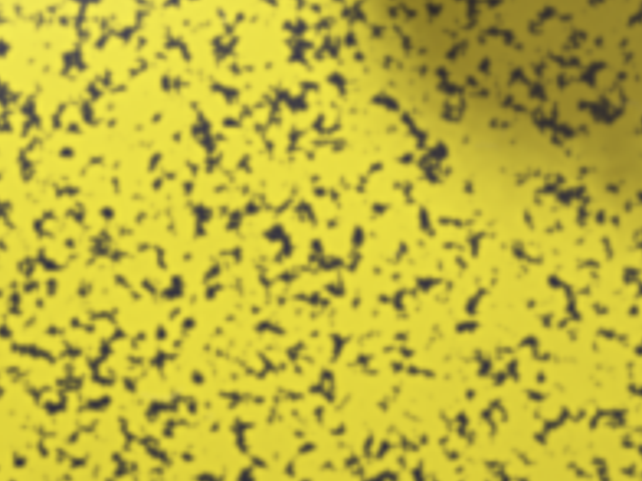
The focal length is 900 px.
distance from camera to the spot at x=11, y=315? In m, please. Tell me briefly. 0.2 m, roughly.
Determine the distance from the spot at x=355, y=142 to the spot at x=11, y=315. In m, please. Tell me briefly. Looks like 0.088 m.
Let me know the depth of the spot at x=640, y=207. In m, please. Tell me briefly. 0.238 m, roughly.
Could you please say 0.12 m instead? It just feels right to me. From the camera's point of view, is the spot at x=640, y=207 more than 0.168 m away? Yes
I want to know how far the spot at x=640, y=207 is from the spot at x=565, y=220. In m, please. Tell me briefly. Straight line: 0.017 m.
